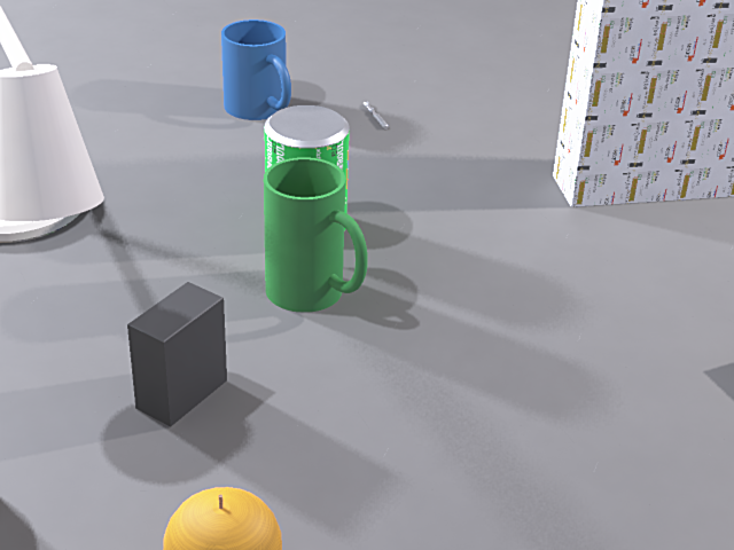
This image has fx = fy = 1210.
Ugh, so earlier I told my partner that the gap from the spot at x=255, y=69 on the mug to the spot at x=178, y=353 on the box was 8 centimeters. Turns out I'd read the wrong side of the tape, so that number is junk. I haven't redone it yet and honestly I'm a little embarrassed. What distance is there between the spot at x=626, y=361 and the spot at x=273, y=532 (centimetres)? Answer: 36.4 centimetres
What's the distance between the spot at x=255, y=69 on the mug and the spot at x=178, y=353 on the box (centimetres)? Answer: 47.2 centimetres
